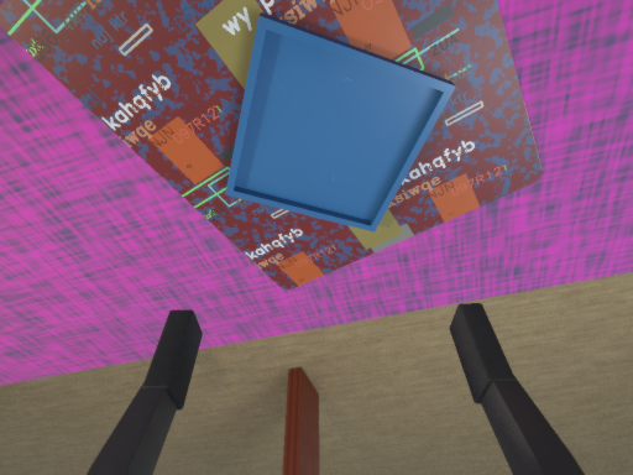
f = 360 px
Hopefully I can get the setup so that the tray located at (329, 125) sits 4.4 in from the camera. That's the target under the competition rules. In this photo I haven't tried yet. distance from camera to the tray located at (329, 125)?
The camera sees the tray located at (329, 125) at a depth of 11.5 in.
